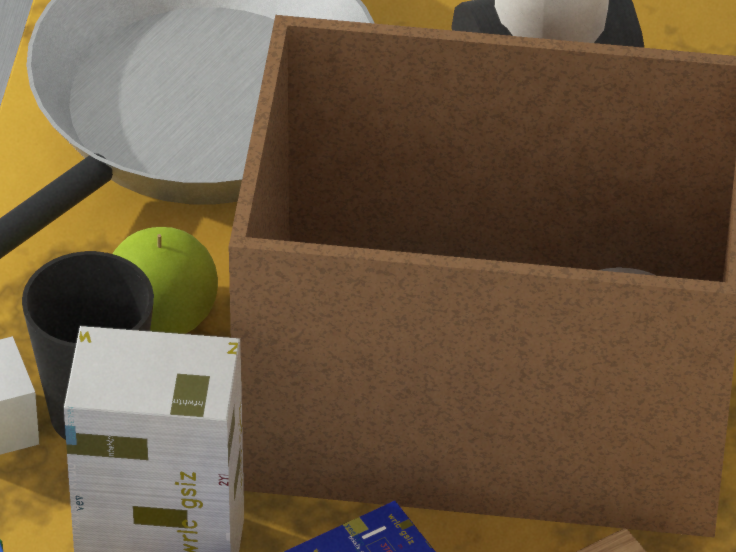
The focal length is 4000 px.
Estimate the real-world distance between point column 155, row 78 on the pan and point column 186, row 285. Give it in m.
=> 0.25 m.
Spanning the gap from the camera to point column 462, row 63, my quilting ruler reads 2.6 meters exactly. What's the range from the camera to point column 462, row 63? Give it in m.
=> 2.6 m.
